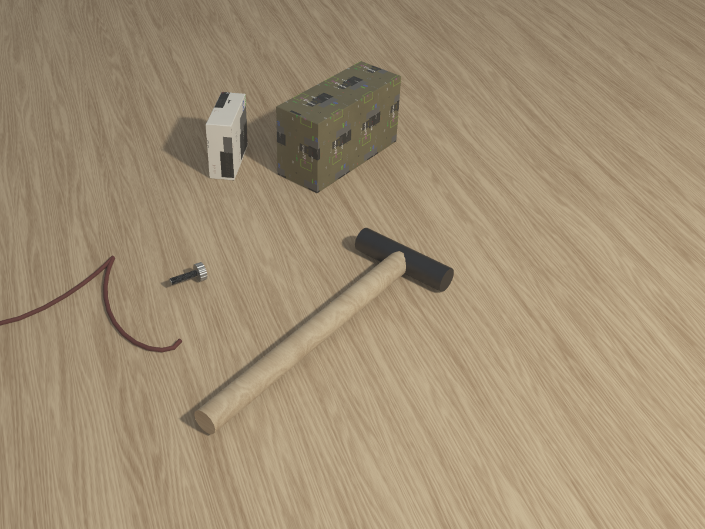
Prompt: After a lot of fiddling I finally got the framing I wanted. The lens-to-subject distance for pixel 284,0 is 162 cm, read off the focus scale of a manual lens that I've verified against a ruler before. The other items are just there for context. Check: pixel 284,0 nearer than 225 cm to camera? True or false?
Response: true

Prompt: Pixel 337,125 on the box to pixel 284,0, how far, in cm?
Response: ~61 cm

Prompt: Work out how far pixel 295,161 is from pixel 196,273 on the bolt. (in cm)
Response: ~23 cm

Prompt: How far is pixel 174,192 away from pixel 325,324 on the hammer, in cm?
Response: ~33 cm

